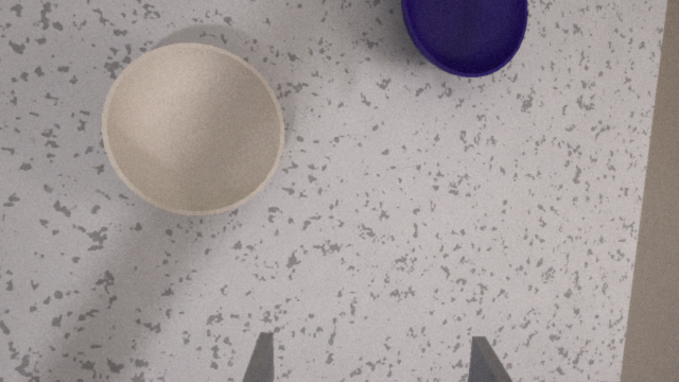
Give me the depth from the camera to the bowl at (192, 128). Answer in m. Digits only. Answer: 0.28
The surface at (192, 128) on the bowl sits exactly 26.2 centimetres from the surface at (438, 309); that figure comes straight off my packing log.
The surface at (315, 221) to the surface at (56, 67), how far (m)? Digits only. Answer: 0.21
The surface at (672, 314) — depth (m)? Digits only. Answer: 1.404
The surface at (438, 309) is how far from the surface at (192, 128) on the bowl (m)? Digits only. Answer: 0.262
